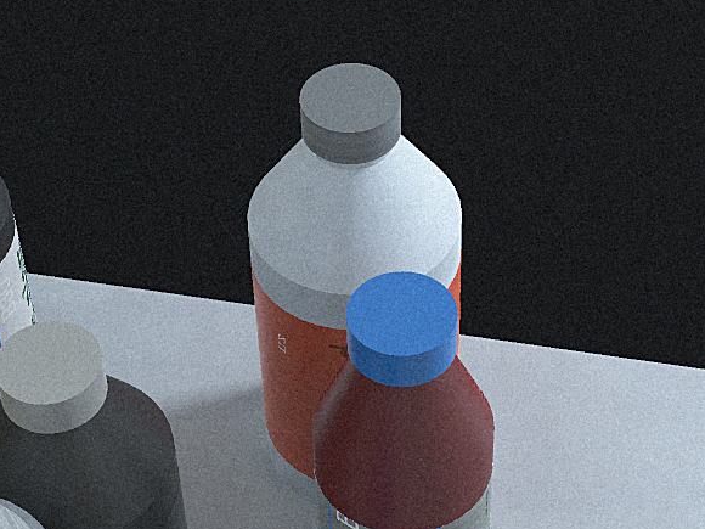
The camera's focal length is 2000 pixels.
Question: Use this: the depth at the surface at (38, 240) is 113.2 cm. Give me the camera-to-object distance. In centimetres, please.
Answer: 113.2

